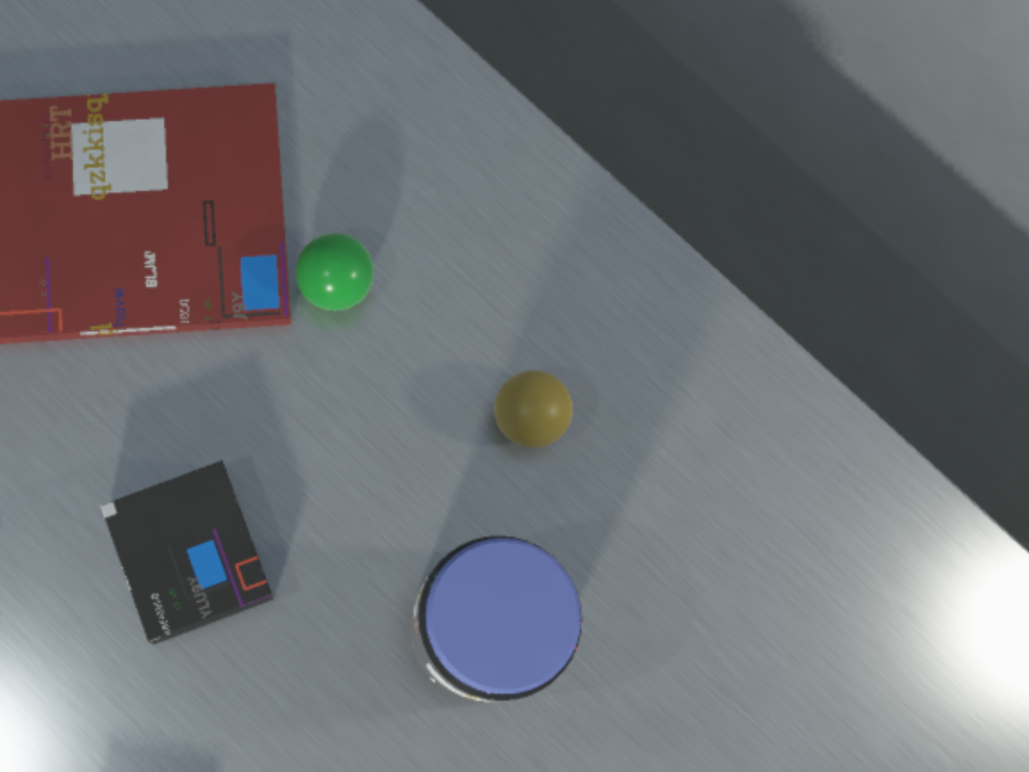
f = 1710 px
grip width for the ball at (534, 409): 4.1 cm
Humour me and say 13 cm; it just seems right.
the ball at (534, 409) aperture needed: 4.1 cm
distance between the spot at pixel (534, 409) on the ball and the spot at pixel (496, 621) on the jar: 14.1 cm
